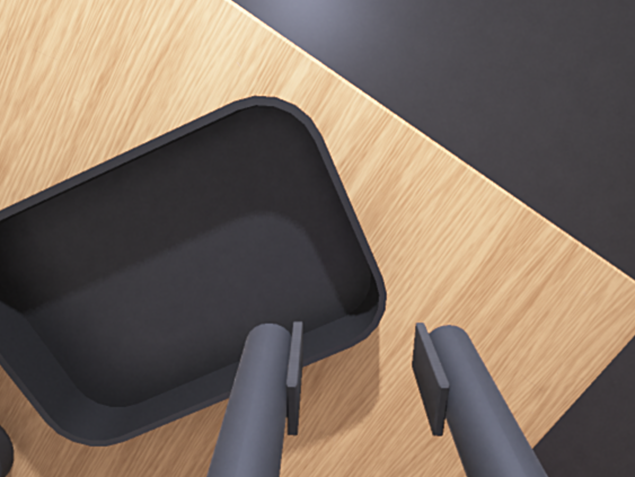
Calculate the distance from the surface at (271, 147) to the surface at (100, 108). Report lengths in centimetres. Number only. 11.5
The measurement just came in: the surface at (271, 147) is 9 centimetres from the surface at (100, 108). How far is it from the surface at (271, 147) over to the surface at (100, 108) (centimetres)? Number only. 9
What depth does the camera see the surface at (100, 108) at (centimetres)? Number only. 23.8
